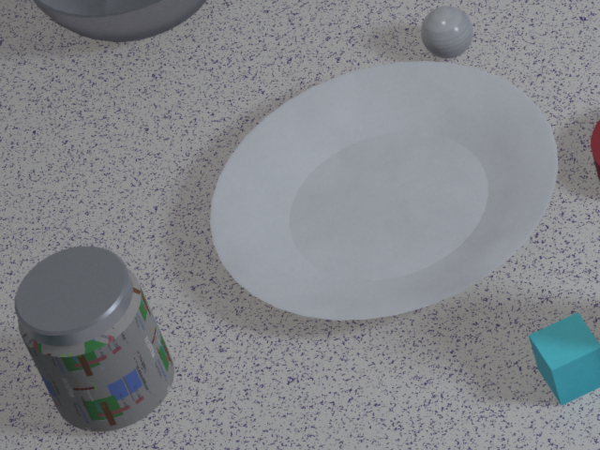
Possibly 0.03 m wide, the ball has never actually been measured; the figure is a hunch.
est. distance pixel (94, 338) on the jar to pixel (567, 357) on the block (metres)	0.31
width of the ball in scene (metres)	0.04
